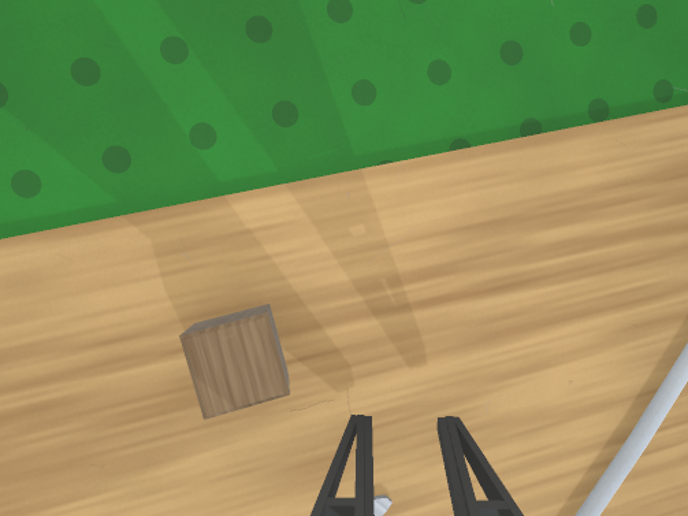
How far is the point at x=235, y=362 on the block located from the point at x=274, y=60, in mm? 85 millimeters
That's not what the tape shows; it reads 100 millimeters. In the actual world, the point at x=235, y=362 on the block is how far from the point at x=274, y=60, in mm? 100 millimeters
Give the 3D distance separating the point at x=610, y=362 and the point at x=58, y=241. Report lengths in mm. 200 millimeters
